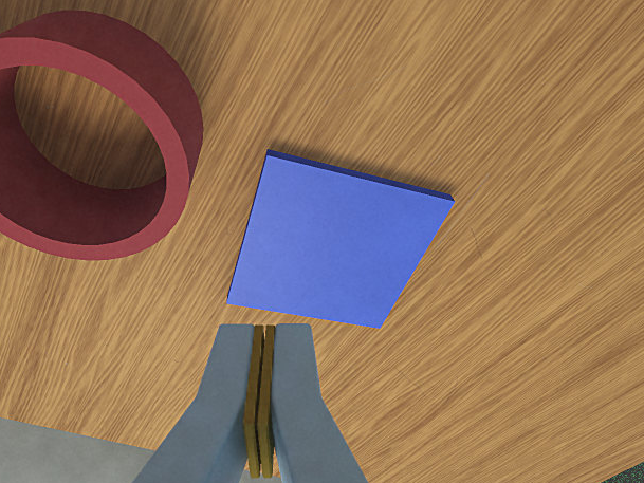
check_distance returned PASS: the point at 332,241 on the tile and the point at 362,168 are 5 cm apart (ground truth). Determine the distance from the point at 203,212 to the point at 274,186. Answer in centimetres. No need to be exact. 5 cm
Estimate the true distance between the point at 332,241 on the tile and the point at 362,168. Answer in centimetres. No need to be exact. Straight line: 5 cm.
